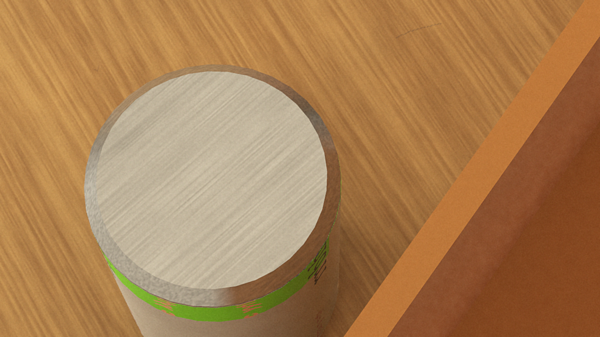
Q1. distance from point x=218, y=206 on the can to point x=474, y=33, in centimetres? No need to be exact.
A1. 17

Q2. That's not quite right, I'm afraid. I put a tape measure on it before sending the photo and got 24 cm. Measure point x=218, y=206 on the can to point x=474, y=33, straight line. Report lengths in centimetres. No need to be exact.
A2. 24

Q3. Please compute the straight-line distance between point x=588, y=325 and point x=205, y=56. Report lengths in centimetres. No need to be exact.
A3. 23

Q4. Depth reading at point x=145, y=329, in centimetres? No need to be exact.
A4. 69

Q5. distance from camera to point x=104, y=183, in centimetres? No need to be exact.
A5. 61

